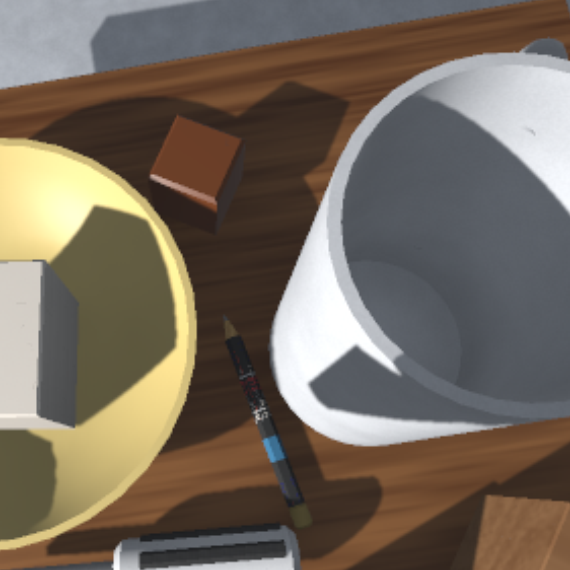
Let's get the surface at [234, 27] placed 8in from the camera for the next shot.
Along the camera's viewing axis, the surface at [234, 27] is 49in out.
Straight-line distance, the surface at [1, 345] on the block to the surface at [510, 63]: 6in.
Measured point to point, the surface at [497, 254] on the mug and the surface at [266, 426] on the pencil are 4in apart.
